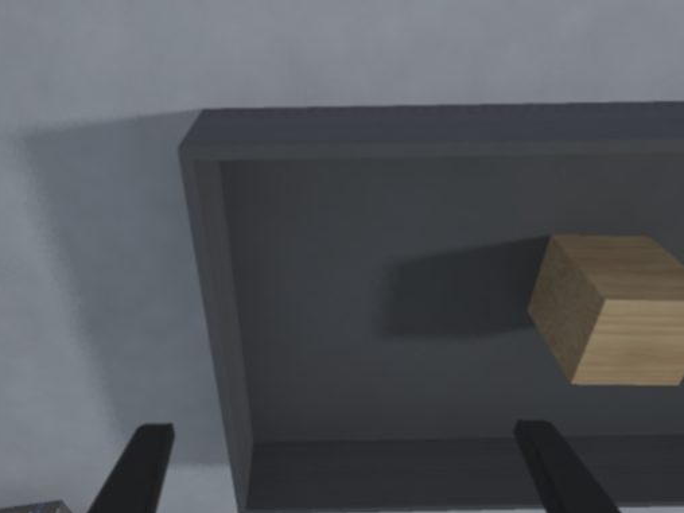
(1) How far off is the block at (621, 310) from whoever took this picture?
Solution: 19 cm
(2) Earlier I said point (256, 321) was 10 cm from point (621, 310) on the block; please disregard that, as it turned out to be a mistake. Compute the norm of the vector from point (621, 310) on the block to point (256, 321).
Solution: 15 cm
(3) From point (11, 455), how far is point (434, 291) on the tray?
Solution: 27 cm
